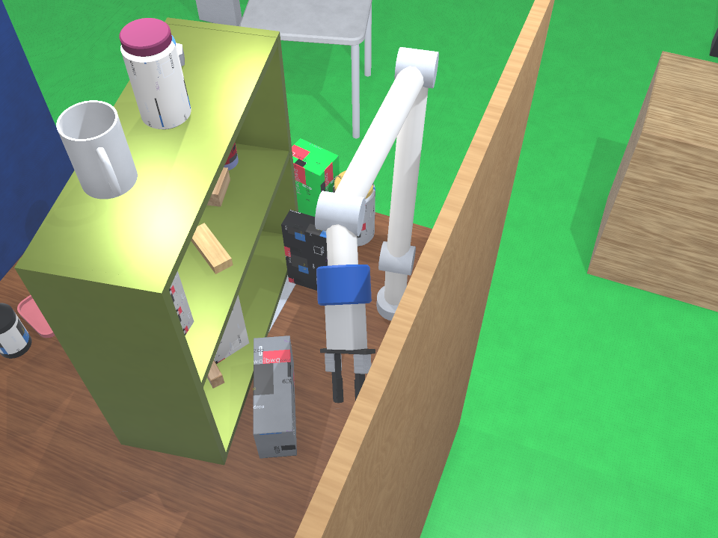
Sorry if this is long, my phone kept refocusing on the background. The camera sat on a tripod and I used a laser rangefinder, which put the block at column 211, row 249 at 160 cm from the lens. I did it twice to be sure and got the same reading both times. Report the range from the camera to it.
160 cm
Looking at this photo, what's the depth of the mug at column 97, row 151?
119.4 cm
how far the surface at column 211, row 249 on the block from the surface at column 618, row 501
193.7 cm
